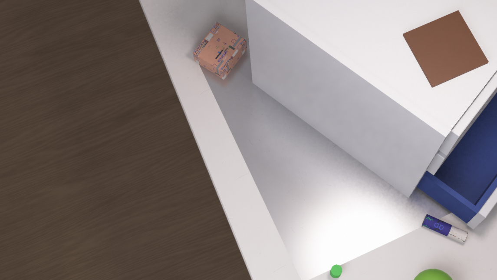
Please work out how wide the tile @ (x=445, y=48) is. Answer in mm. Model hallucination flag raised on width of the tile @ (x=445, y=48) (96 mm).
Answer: 76 mm or so.
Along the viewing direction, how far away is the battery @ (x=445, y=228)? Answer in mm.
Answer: Looks like 1152 mm.
